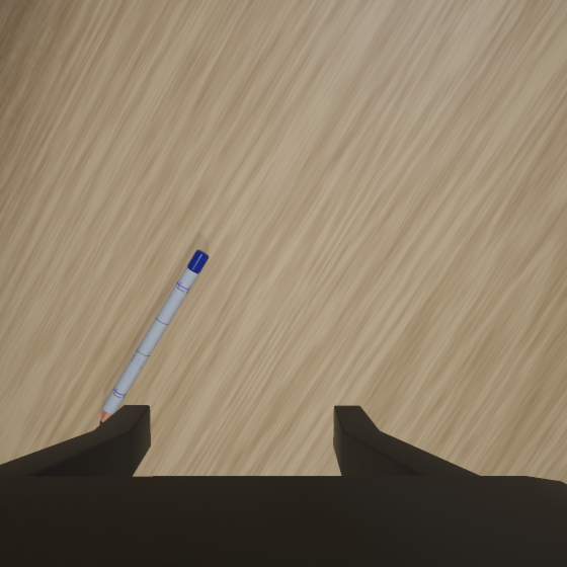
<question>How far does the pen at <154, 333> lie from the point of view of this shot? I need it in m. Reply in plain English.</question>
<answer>0.291 m, roughly.</answer>
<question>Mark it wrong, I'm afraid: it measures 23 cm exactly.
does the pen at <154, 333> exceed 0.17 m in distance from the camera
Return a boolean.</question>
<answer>True</answer>
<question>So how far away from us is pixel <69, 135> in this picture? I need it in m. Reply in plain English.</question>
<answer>0.228 m from the camera.</answer>
